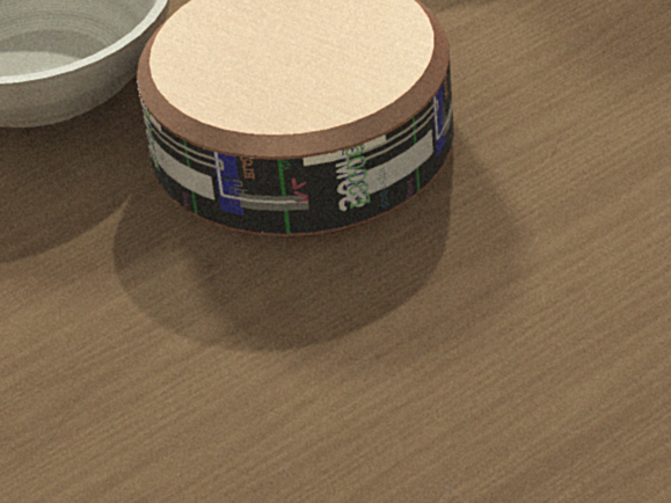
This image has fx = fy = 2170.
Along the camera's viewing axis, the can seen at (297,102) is 56.6 cm out.
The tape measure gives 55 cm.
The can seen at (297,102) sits 55 cm from the camera.
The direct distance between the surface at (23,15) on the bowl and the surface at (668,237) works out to 20.7 cm.
